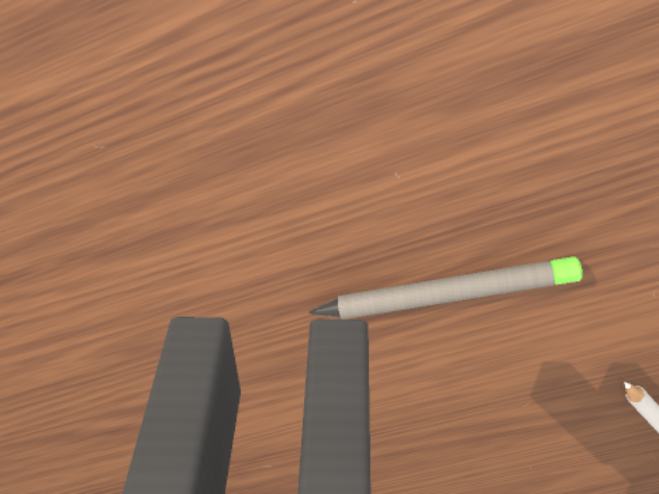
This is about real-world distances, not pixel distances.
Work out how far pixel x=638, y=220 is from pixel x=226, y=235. About 15.2 centimetres
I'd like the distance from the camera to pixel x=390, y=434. About 33.3 centimetres
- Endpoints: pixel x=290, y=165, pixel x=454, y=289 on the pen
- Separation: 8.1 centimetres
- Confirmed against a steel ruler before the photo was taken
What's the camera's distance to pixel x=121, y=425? About 32.6 centimetres
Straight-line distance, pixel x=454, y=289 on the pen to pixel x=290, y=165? 8.1 centimetres
